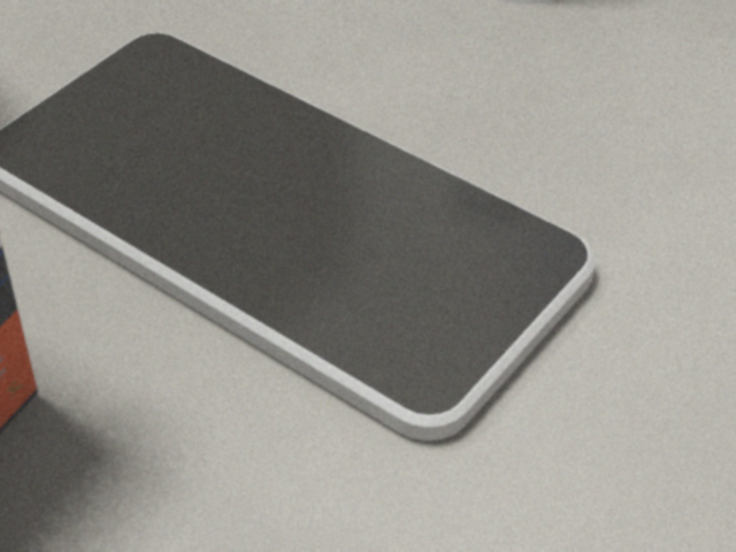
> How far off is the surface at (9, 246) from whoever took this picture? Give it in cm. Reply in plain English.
Approximately 34.6 centimetres.
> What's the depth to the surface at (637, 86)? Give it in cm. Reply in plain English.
Approximately 39.7 centimetres.
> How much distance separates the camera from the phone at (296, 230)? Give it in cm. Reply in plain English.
It's about 34 centimetres away.
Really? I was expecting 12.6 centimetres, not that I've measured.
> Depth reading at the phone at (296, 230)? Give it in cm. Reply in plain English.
Roughly 34 centimetres.
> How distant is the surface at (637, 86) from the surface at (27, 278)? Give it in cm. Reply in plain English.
Around 18.3 centimetres.
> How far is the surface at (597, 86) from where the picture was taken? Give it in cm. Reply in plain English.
Somewhere near 39.7 centimetres.
